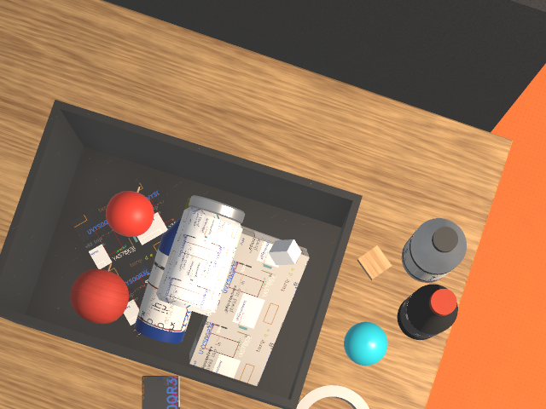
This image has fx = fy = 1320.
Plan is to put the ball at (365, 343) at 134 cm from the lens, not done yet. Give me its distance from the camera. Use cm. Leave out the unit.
168
